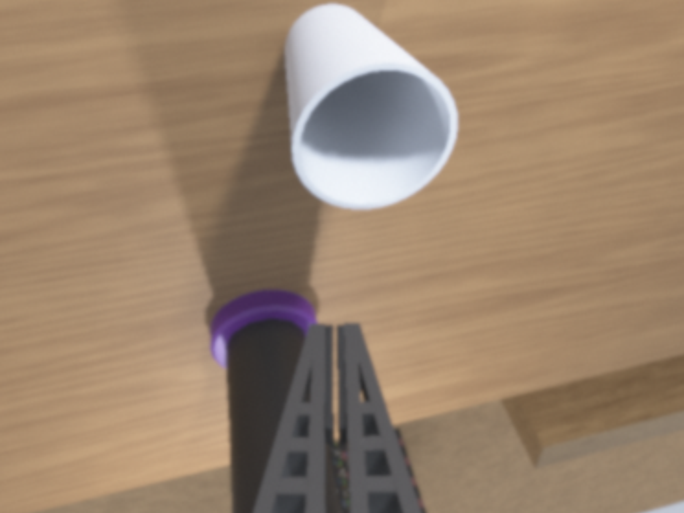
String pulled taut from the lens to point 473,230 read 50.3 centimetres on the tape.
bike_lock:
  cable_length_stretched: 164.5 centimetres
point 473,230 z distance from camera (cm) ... 50.3
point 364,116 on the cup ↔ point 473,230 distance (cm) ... 21.1
